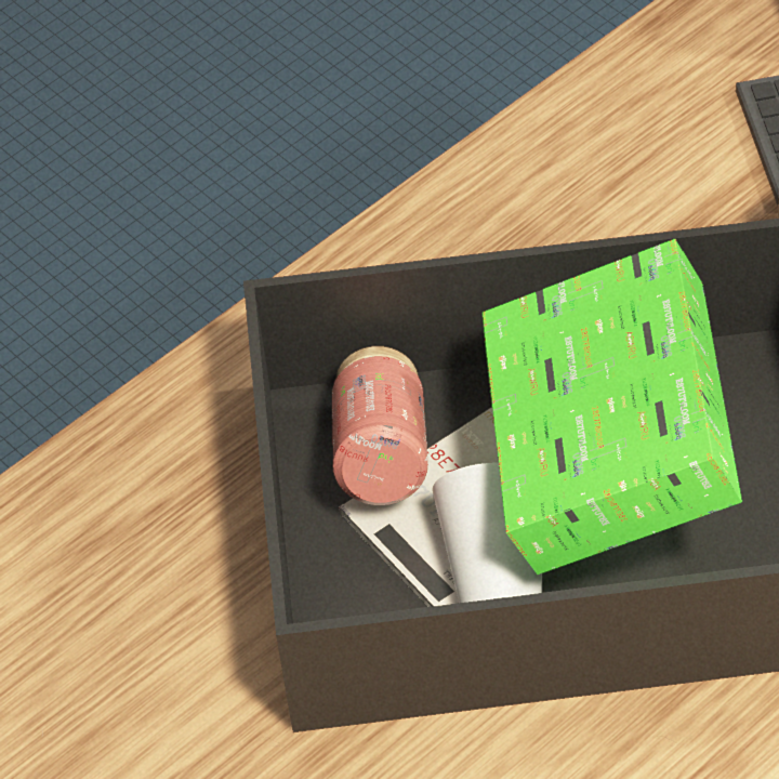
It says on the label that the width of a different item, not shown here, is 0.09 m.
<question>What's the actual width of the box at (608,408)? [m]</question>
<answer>~0.16 m.</answer>
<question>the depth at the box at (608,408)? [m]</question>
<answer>~1.92 m.</answer>
